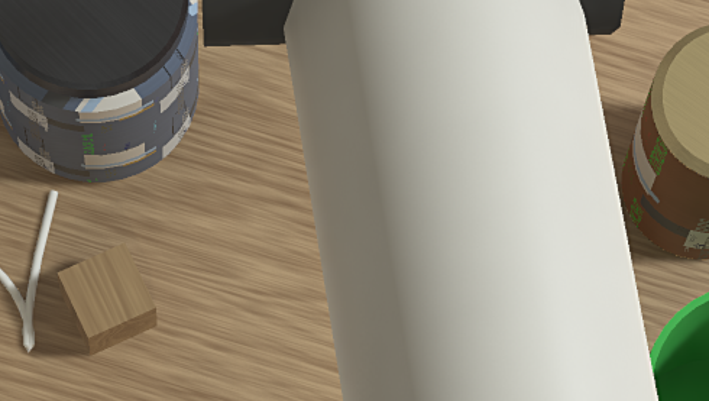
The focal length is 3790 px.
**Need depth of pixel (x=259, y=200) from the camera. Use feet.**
5.2

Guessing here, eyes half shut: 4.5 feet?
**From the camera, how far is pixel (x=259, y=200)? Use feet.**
5.2

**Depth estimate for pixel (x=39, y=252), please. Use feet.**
5.2

